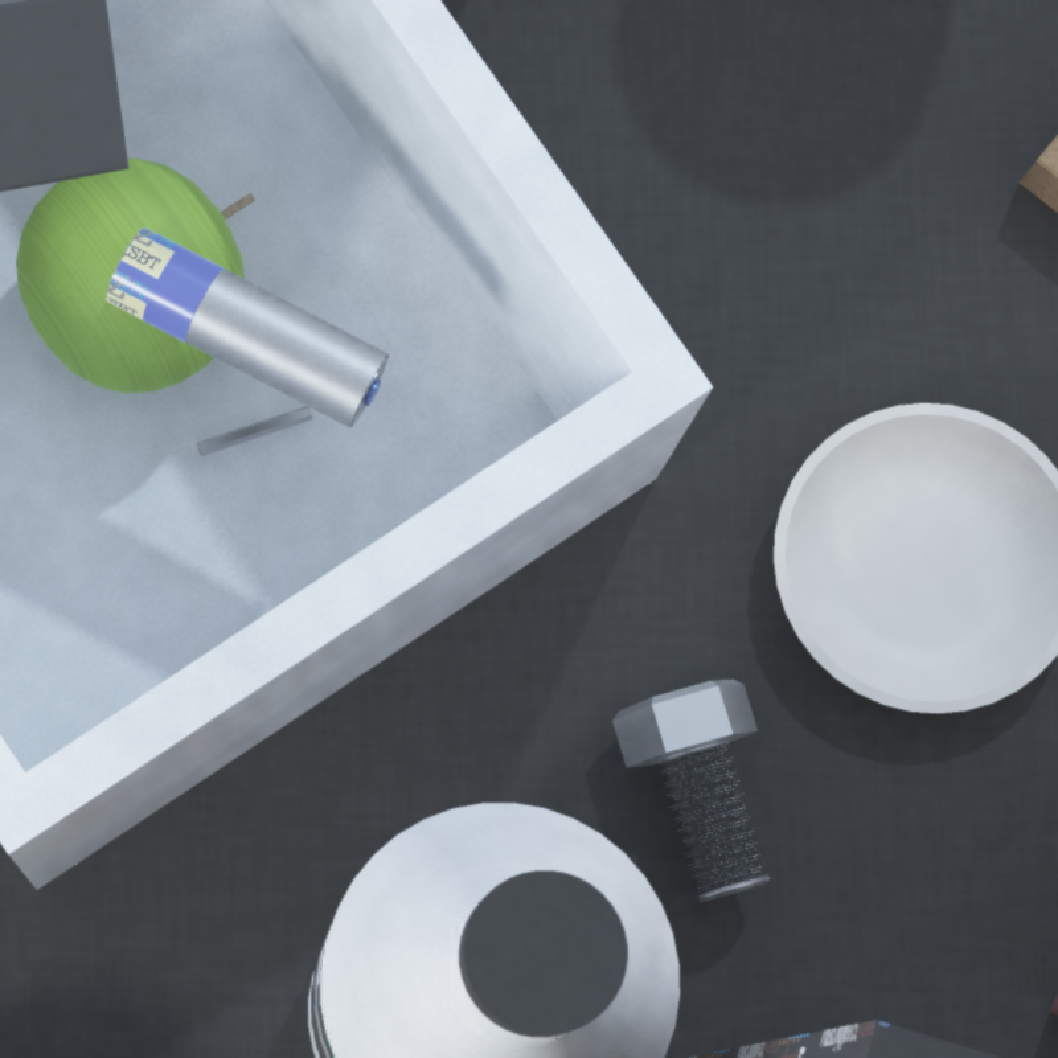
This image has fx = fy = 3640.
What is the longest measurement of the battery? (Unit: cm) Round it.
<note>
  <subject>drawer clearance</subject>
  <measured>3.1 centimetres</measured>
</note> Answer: Estimated 7 centimetres.
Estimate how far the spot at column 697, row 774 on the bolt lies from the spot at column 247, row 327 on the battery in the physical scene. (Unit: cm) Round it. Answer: It comes to 17 centimetres.
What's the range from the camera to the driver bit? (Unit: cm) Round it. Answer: That's 98 centimetres.
